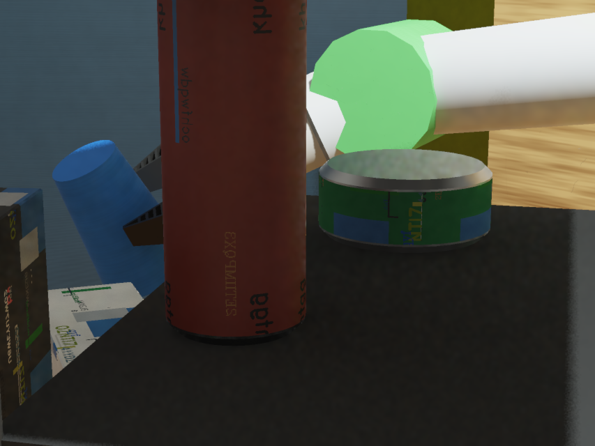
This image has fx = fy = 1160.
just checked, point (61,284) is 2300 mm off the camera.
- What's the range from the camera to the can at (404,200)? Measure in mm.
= 428
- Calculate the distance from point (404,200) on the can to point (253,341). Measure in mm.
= 112
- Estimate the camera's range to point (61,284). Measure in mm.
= 2300
